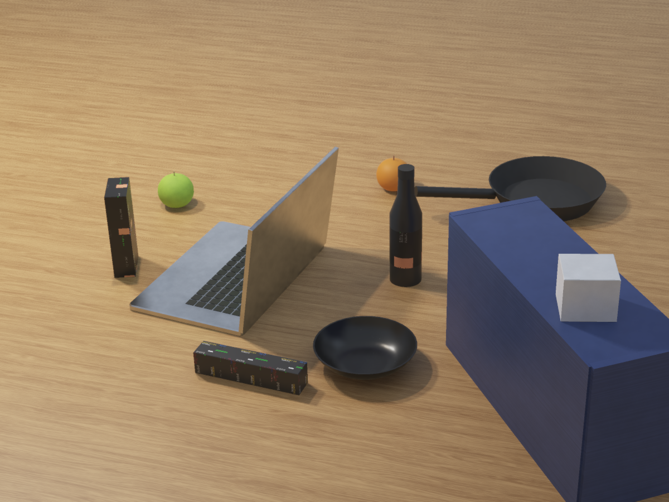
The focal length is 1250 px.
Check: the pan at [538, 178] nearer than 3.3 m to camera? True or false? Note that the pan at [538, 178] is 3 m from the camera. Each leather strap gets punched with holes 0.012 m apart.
true

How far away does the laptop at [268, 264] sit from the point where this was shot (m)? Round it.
2.4 m

